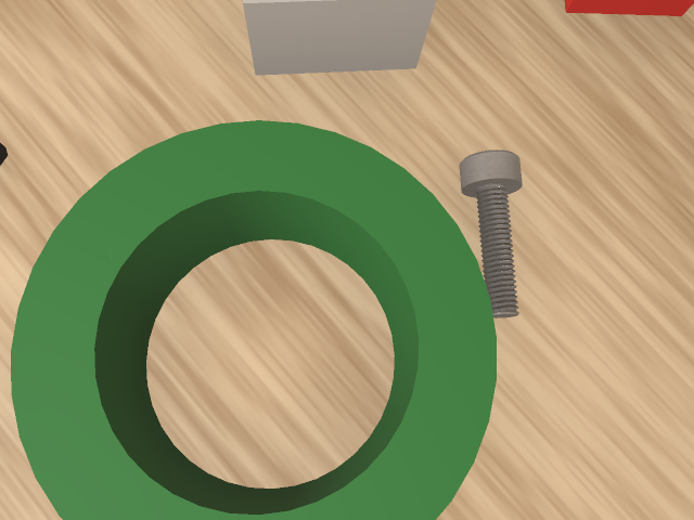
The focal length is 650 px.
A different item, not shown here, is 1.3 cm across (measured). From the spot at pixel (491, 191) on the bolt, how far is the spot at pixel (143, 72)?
They're about 12.2 cm apart.
